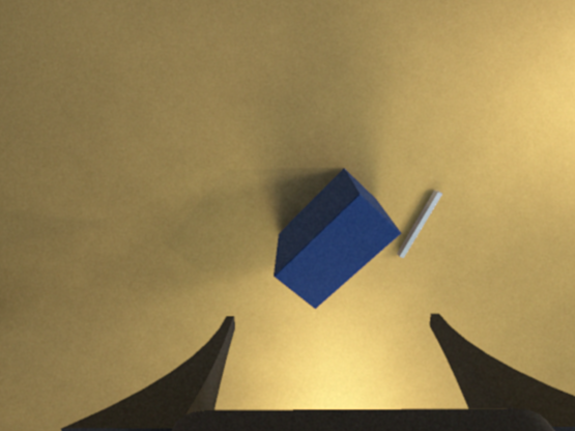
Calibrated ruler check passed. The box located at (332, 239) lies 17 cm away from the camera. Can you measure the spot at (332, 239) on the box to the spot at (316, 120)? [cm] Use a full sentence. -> From the spot at (332, 239) on the box to the spot at (316, 120) it is 8 cm.
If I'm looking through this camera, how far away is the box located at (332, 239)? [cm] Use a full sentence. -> The camera sees the box located at (332, 239) at a depth of 17 cm.
